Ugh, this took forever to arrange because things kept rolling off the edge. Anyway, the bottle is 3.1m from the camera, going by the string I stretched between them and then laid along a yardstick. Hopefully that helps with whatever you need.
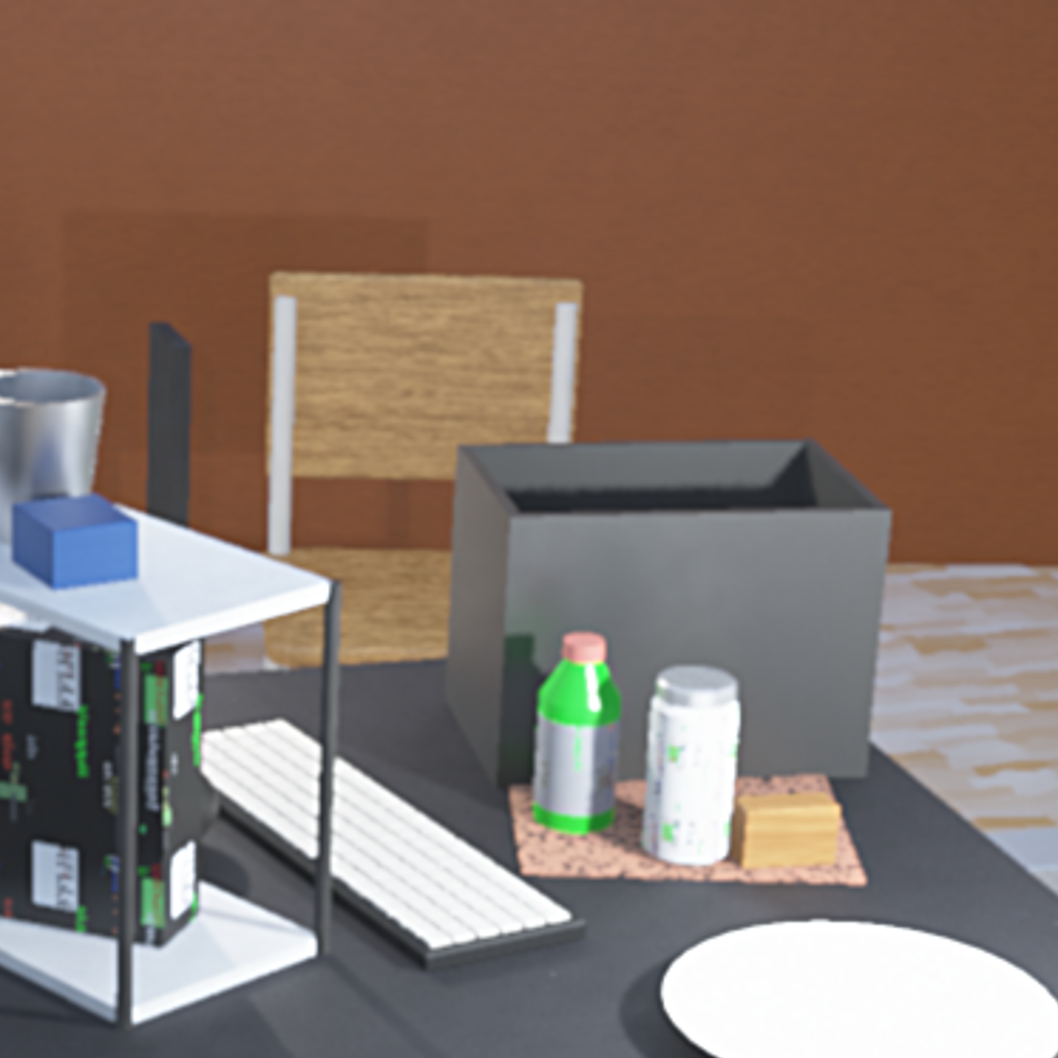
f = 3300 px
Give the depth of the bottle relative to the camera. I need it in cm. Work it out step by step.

Depth ≈ 310.0 cm, as given
So the depth is 310.0 cm.
